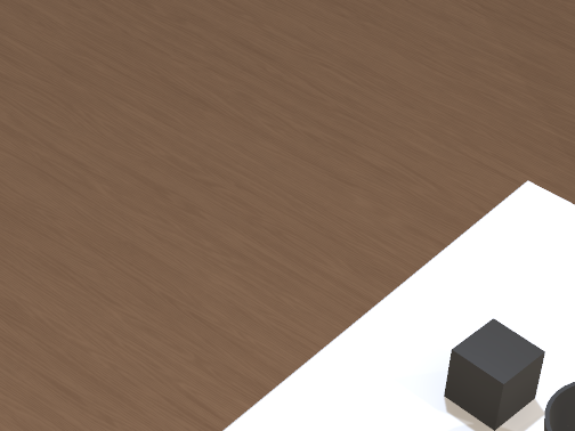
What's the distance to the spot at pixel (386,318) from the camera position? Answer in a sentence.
That's 1214 millimetres.
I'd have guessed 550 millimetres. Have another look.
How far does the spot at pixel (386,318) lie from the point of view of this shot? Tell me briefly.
Roughly 1214 millimetres from the viewpoint.
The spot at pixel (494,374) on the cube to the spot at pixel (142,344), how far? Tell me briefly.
Estimated: 1408 millimetres.
